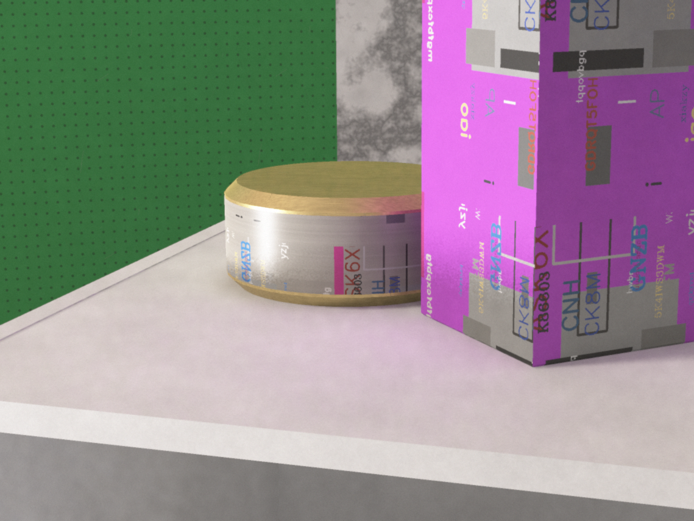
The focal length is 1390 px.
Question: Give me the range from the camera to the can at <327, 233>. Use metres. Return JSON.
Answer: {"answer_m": 0.432}

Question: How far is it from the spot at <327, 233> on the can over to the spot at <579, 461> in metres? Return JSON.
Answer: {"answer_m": 0.147}

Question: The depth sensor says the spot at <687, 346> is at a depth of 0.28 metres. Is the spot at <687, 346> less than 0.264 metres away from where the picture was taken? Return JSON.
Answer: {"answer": false}

